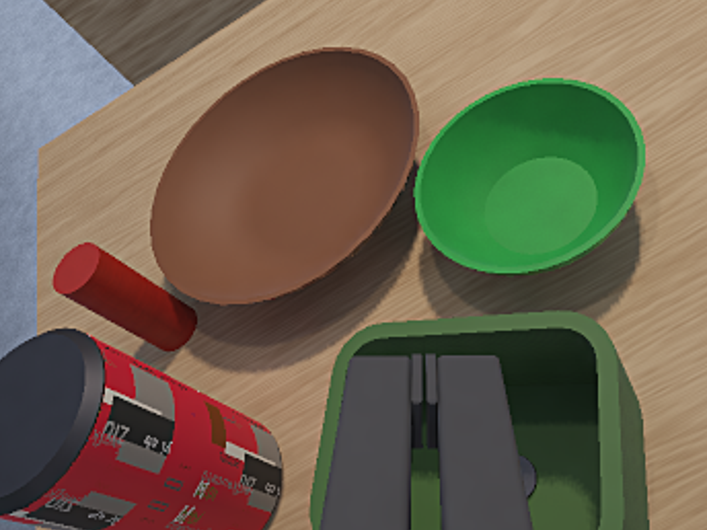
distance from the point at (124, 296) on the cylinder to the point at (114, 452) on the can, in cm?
~13.1cm

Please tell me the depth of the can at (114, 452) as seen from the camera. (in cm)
~24.6cm

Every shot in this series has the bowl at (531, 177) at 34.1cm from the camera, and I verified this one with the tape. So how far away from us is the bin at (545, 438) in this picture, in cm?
~27.9cm

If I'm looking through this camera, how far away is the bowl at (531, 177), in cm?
34.1cm

